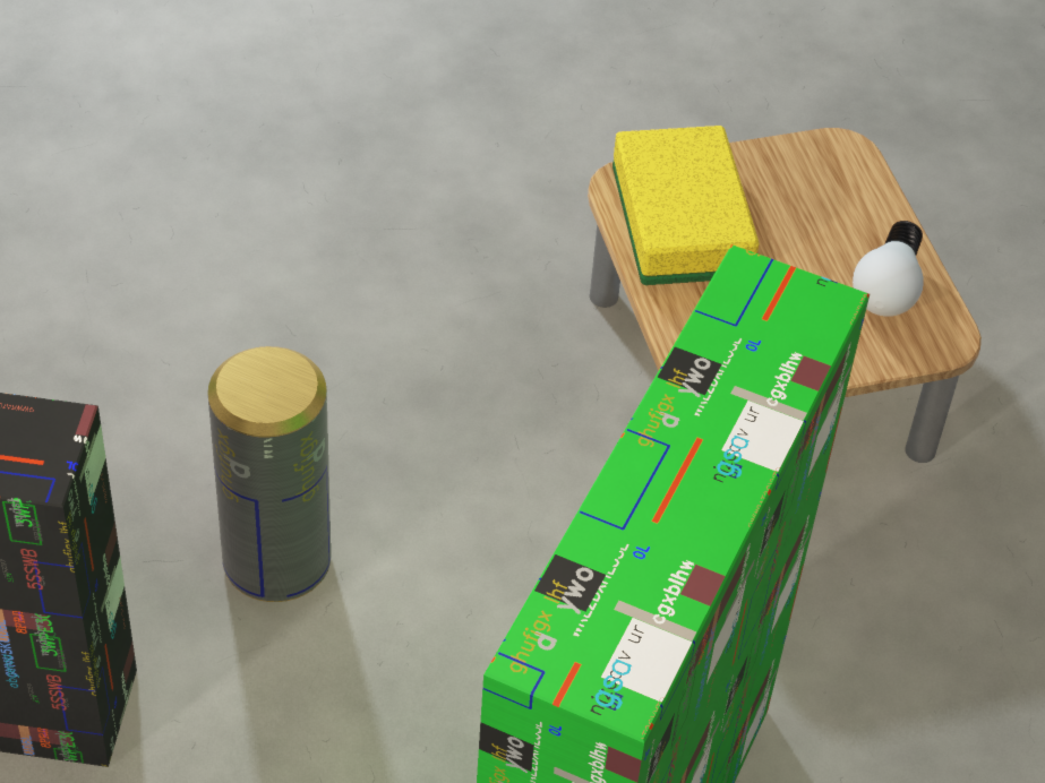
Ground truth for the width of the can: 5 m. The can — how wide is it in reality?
5 m can't be right. It looks like about 5 cm.
